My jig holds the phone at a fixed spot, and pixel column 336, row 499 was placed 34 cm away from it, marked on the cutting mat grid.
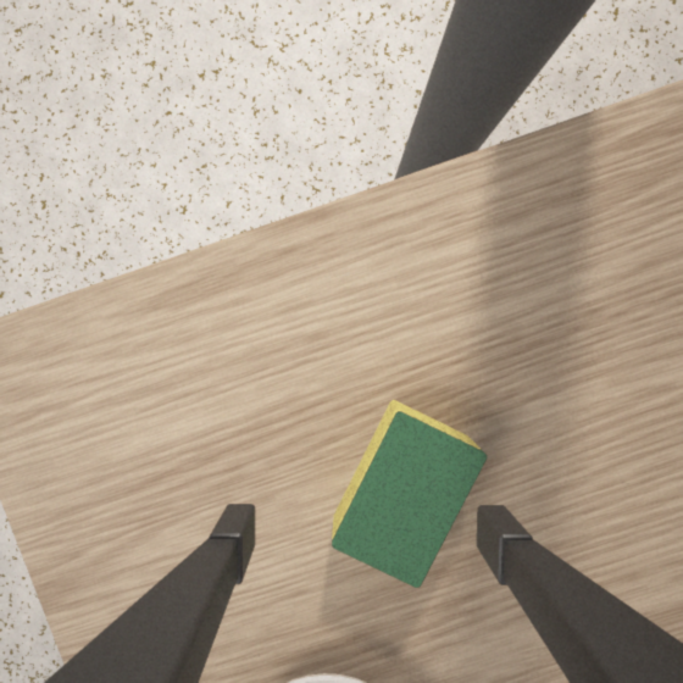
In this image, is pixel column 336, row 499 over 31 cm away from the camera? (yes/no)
yes

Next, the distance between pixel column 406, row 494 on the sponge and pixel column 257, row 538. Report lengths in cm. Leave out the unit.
13

